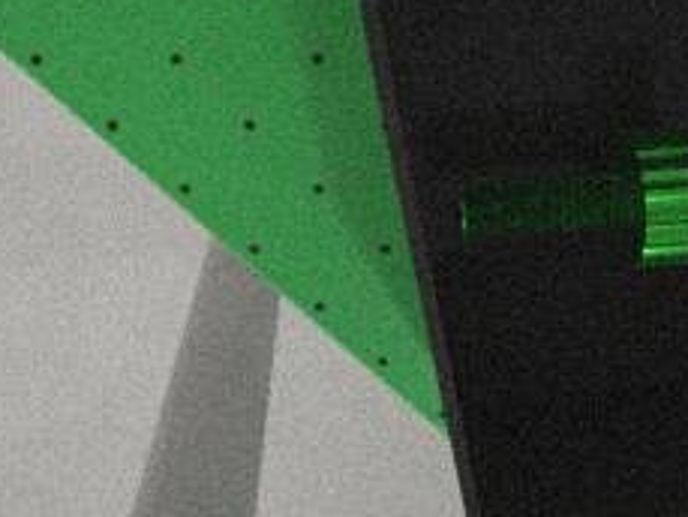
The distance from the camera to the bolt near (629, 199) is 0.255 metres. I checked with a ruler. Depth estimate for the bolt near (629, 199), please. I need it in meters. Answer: 0.255 metres
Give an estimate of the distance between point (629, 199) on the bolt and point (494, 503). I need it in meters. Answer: 0.092 metres
